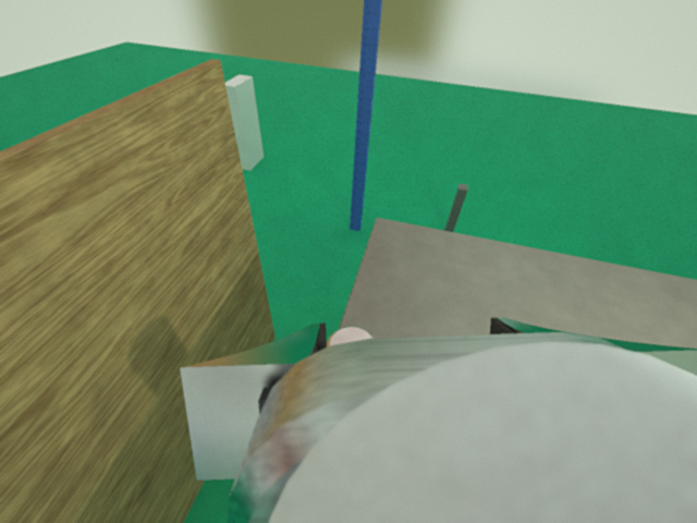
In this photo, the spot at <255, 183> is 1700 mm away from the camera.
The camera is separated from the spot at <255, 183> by 1700 mm.
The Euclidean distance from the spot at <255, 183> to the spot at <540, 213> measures 1449 mm.
